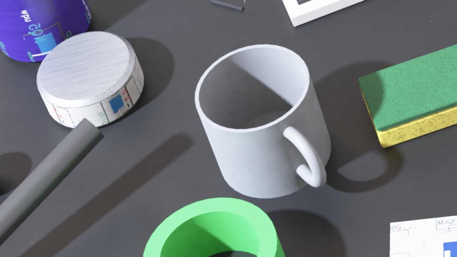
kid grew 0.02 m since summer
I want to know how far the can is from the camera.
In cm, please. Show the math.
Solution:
Actual size ≈ 8.4 cm
Endpoints: (44, 101), (137, 58)
Size in pixels = √((137 - 44)² + (101 - 58)²) = 102 px
Focal length ≈ 2050 px
Depth = focal length · actual size / size in pixels = 2050 · 8.4 / 102 = 168.8 cm
